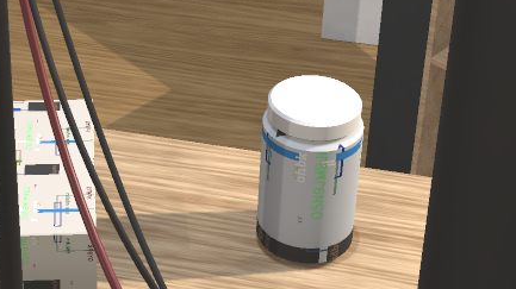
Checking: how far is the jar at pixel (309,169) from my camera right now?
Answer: 33.7 in
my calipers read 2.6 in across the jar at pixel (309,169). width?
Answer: 2.6 in
